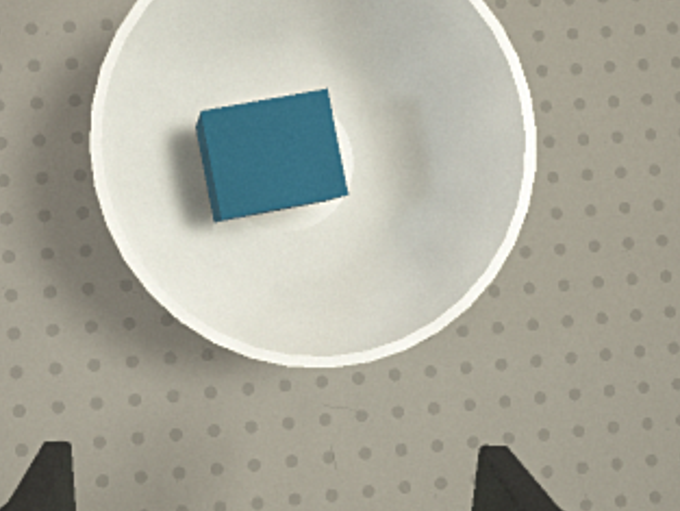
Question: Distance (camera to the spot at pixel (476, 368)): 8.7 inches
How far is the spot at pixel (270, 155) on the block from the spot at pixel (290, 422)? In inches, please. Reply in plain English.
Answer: I get 3.2 inches.

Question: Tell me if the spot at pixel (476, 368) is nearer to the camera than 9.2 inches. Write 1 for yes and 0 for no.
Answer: 1

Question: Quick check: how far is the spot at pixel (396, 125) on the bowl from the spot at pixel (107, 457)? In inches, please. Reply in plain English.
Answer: It comes to 5.1 inches.

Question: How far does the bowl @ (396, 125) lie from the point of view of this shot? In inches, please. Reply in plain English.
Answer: 8 inches.

